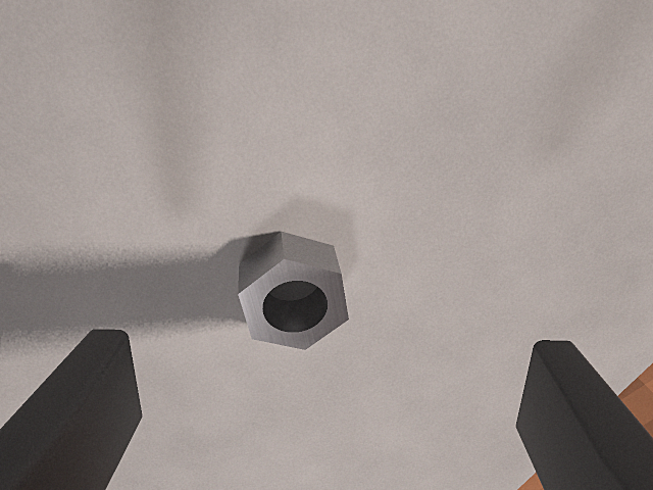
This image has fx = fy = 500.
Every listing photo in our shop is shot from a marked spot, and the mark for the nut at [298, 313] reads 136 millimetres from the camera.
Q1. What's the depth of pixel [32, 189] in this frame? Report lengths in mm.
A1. 115 millimetres from the camera.

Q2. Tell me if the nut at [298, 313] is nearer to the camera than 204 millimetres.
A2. yes

